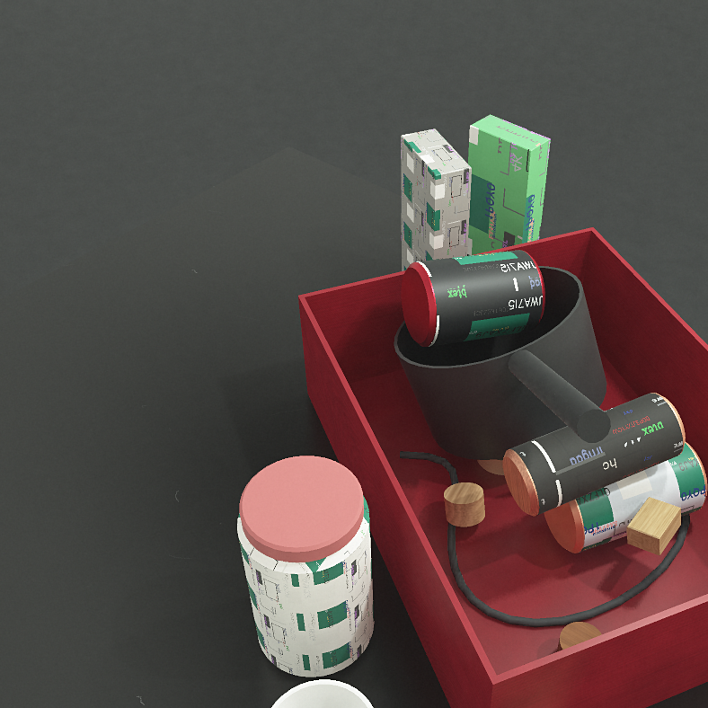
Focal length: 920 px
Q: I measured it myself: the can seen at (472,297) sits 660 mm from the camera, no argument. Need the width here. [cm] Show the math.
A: Distance = 66.0 cm, as given
Endpoints: (468, 256), (478, 337)
Span in pixels = sqrt((478 - 468)^2 + (337 - 256)^2) = 82 px
Actual span = distance * span in pixels / focal length = 66.0 * 82 / 920 = 5.9 cm
